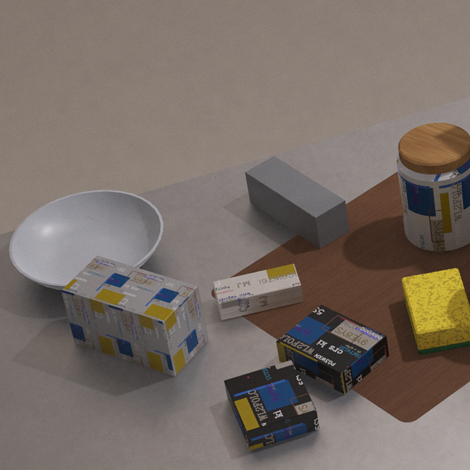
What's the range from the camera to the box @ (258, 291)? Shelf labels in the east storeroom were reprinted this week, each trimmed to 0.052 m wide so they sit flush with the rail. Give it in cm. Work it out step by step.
Physical span ≈ 9.1 cm
Edge pixels: (217, 301), (300, 282)
Span in pixels = √((300 - 217)² + (301 - 282)²) = 85 px
Focal length ≈ 1980 px
Depth = focal length × physical span / span in pixels = 1980 × 9.1 / 85 = 212.0 cm
